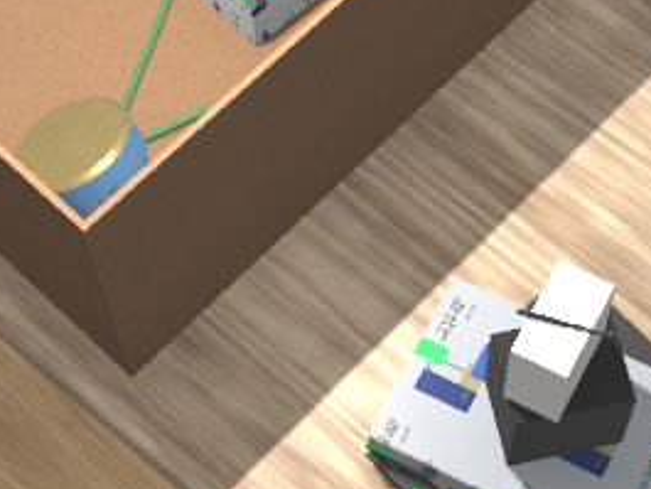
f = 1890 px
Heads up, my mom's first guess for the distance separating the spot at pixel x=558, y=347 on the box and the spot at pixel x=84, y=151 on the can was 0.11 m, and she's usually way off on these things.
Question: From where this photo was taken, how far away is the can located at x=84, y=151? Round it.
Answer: Looks like 1.23 m.

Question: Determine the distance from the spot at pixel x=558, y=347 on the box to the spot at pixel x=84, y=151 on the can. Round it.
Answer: I'd say 0.37 m.

